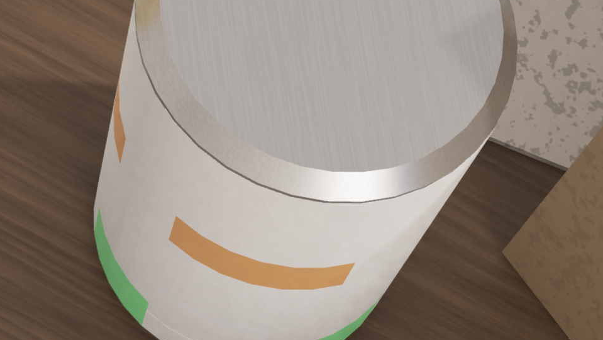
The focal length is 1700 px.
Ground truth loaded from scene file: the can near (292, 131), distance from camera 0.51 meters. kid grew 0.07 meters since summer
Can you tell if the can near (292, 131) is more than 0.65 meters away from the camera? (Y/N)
N
